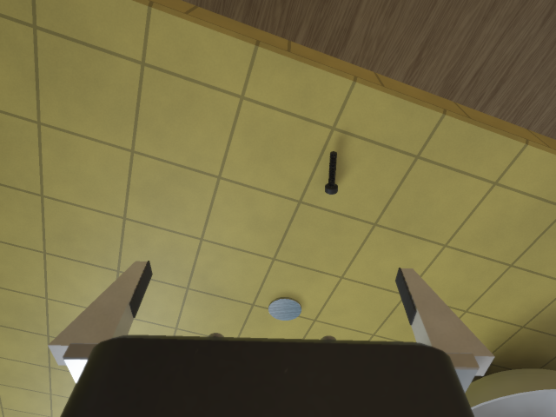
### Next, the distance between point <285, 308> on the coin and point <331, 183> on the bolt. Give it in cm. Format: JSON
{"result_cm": 11.7}

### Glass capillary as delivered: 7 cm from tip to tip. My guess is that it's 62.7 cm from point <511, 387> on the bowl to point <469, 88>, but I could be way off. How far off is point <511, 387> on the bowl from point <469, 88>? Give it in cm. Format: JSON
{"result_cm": 99.9}

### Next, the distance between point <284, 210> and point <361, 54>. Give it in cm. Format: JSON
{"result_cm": 93}

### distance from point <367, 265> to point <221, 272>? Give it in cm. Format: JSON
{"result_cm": 10.3}

